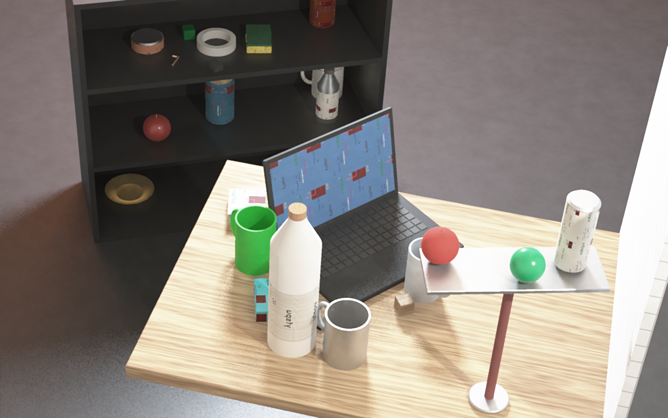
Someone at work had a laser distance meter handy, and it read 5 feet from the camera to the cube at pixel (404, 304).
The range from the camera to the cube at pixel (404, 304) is 5 feet.
